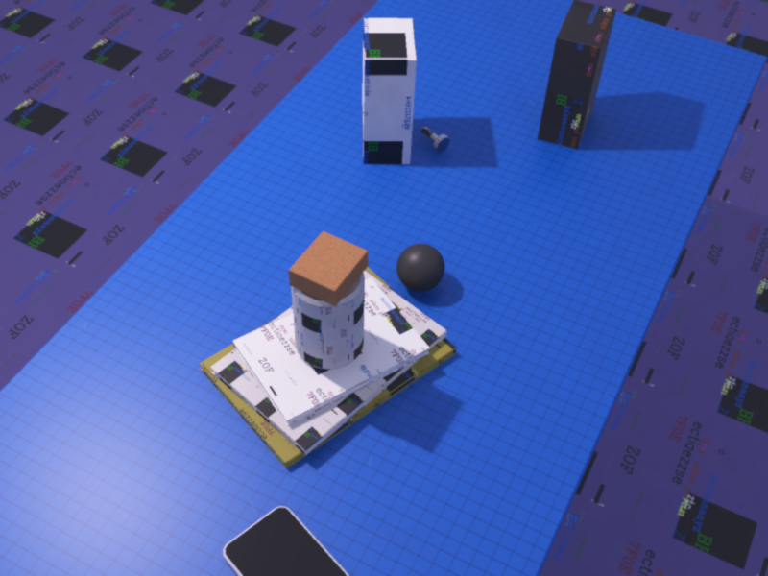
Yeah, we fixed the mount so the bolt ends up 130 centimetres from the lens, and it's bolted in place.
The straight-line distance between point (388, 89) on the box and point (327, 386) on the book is 40.3 centimetres.
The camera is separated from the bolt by 130 centimetres.
